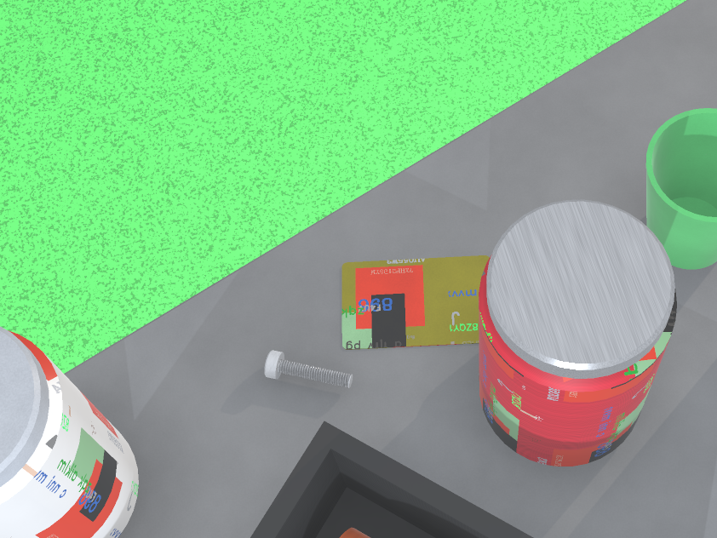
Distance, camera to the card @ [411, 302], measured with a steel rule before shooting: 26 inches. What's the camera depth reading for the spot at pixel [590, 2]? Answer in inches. 70.3
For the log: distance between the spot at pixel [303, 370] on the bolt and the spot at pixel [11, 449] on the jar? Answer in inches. 7.5
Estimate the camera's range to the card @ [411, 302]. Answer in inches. 26
